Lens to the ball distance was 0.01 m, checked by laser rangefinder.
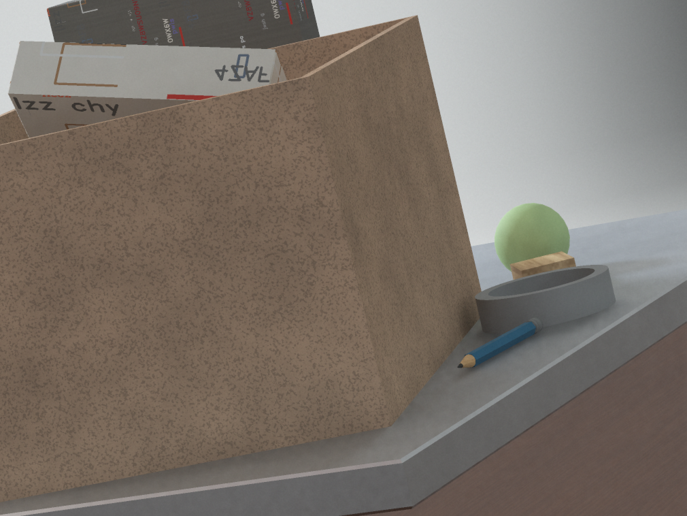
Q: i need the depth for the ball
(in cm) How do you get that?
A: 0.01 m can't be right, so I'll go by the picture.
Real size ~ 5.5 cm
Endpoints: (494, 244), (564, 222)
Size in the image = sqrt((564 - 494)**2 + (244 - 222)**2) = 73 px
Focal length ~ 3380 px
Distance from the camera = focal length * real size / size in the image = 3380 * 5.5 / 73 = 254.7 cm
